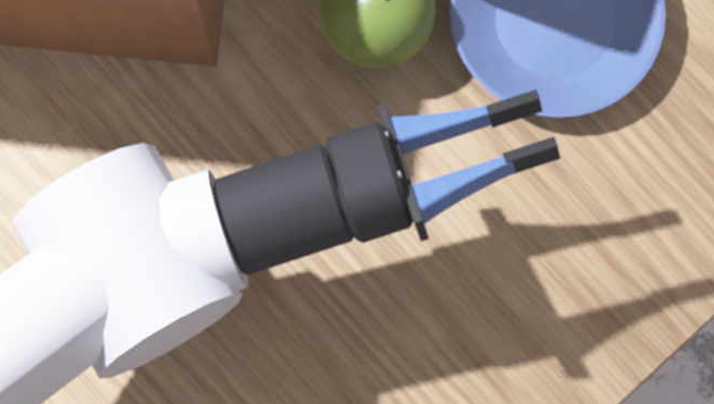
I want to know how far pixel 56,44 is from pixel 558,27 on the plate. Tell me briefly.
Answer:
Around 1.2 feet, point to point.
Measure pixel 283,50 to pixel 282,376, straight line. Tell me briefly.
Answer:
About 0.8 feet apart.
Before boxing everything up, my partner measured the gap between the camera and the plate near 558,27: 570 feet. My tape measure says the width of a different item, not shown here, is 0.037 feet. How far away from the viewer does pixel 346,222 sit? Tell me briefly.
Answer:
4.1 feet or so.
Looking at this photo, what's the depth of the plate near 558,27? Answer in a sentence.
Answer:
About 4.6 feet, going by the photo. Is 570 feet a typo?
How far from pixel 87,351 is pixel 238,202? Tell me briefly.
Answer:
0.4 feet or so.
